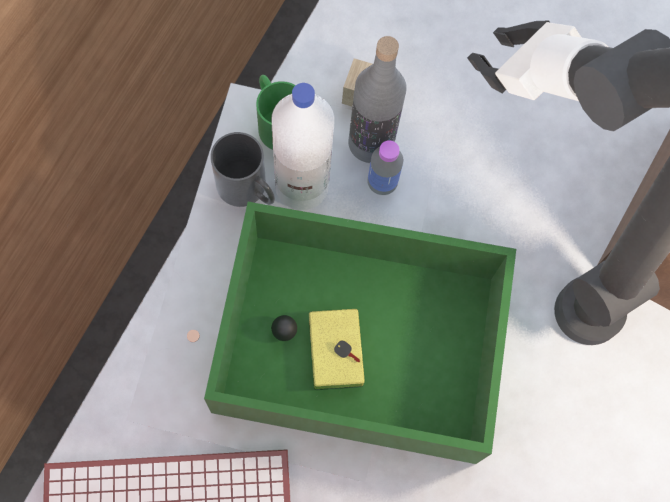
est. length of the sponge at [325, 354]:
12cm
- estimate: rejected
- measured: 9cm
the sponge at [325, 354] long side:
9cm
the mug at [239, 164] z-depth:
120cm
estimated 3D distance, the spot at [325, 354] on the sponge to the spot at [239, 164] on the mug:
27cm
